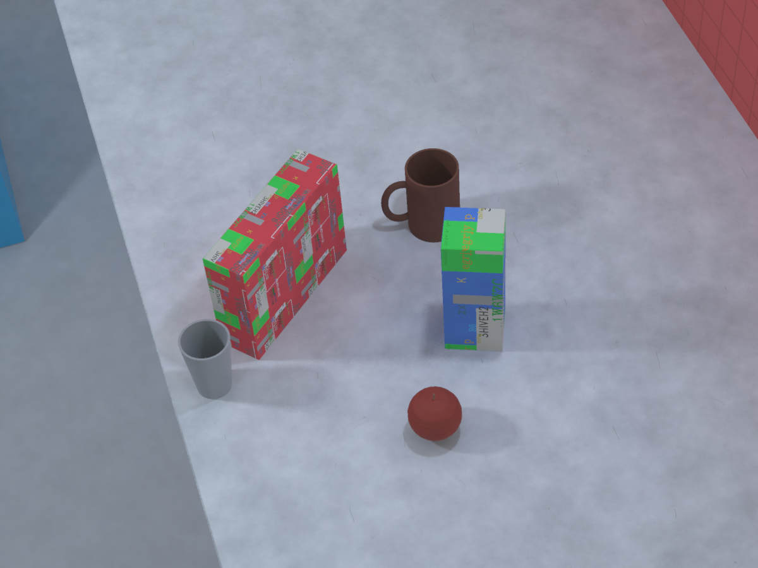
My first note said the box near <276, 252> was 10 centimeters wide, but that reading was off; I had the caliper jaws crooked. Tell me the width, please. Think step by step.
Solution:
Depth ≈ 205.3 cm
Opposite edges: (220, 322), (338, 174)
Size in pixels = √((338 - 220)² + (322 - 174)²) = 189 px
Focal length ≈ 1580 px
Real size = depth · size in pixels / focal length = 205.3 · 189 / 1580 = 24.6 cm
